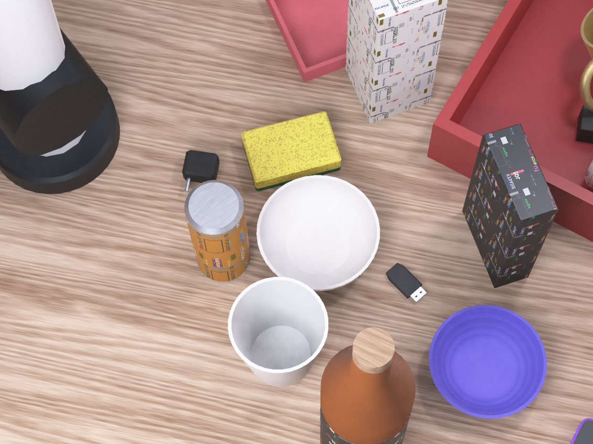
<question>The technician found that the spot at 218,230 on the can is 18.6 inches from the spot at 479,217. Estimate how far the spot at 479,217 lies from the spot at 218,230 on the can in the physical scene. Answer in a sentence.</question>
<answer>The Euclidean distance from the spot at 218,230 on the can to the spot at 479,217 measures 18.6 inches.</answer>
